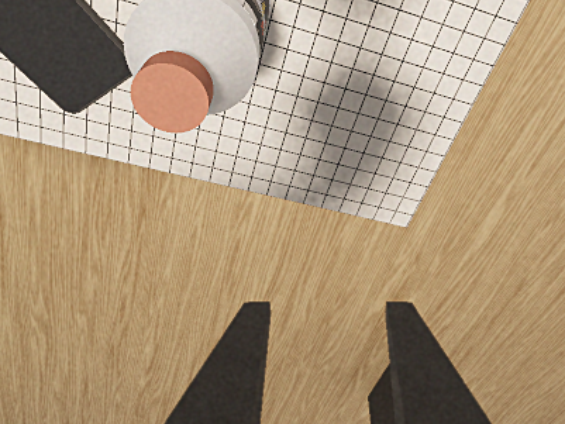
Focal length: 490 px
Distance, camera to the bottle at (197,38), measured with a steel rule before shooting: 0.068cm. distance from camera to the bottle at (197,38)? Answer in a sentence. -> I think there's been a mix-up: it looks like 20.4cm, not 0.068cm.
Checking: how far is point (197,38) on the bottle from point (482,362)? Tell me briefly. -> Just about 175.4cm.
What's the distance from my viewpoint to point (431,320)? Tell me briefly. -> 154cm or so.
